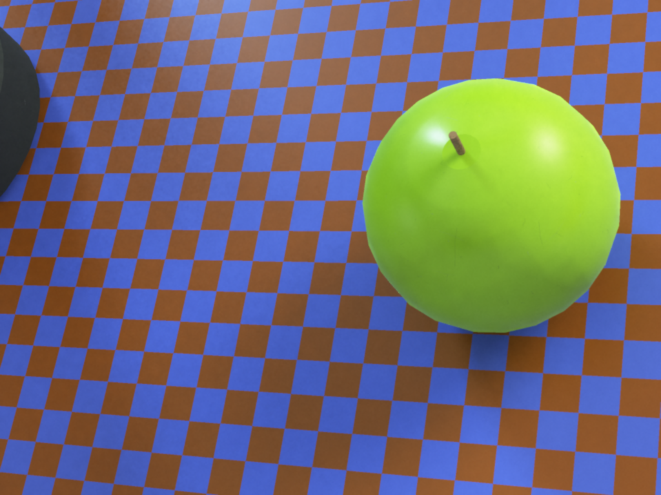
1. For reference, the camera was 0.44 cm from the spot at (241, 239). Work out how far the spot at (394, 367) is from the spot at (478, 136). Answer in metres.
0.098 meters
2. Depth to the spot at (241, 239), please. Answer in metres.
0.44 cm can't be right. It looks like about 0.439 meters.
